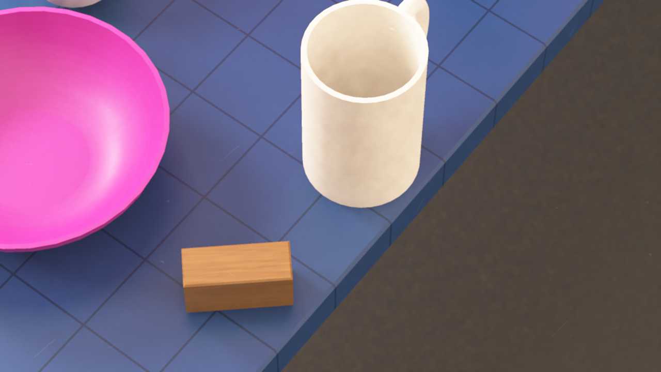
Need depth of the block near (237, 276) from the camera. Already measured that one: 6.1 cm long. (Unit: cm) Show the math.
Real size = 6.1 cm (given)
Endpoints: (182, 280), (292, 273)
Size in the image = √((292 - 182)² + (280 - 273)²) = 110 px
Focal length ≈ 1960 px
Distance = focal length · real size / size in the image = 1960 · 6.1 / 110 = 108.7 cm
